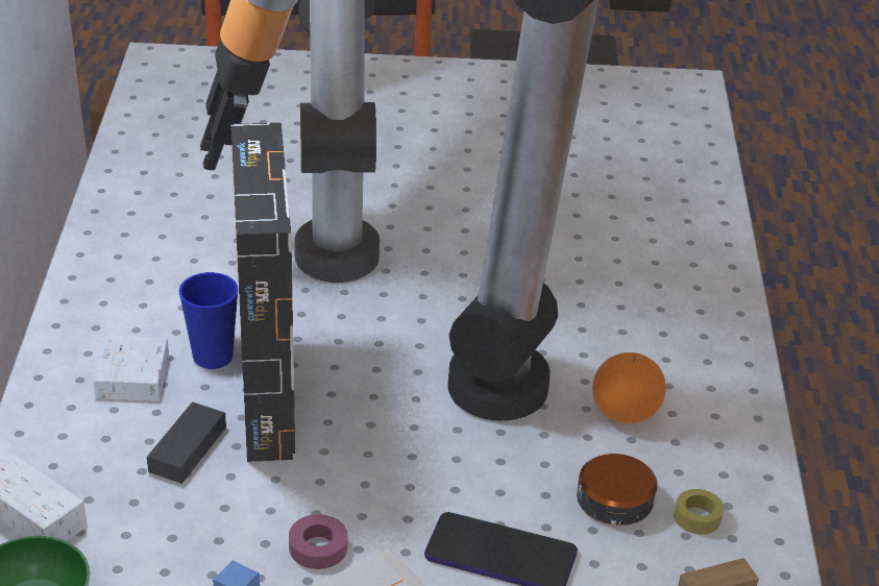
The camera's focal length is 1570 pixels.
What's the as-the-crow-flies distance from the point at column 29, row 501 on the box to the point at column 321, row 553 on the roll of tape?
0.32 m
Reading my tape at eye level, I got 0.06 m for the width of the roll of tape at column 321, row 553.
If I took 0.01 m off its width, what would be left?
0.05 m
